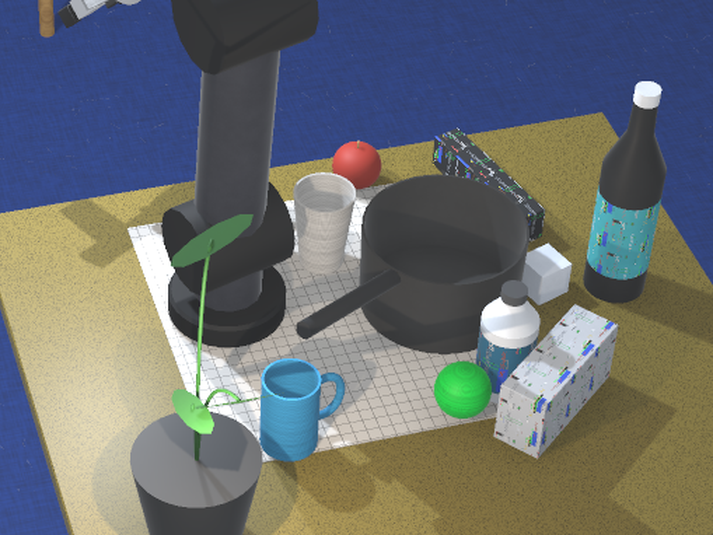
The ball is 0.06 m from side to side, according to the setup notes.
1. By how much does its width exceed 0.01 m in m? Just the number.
0.05
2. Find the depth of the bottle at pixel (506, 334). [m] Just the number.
2.39
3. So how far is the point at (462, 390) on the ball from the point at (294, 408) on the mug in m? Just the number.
0.19
